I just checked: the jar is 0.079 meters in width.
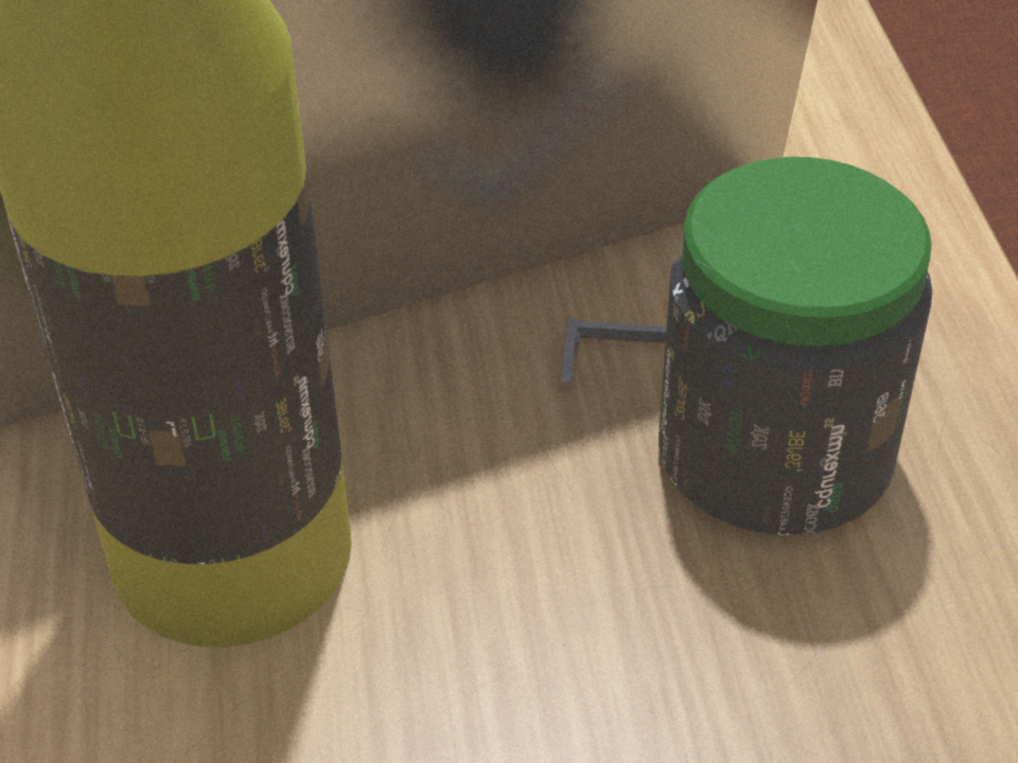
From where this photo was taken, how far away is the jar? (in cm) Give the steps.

Real size: about 7.9 cm (given)
Edge pixels: (667, 317), (915, 372)
Size in the image = sqrt((915 - 667)^2 + (372 - 317)^2) = 254 px
Focal length: about 1710 px
Depth = focal length * real size / size in the image = 1710 * 7.9 / 254 = 53.2 cm
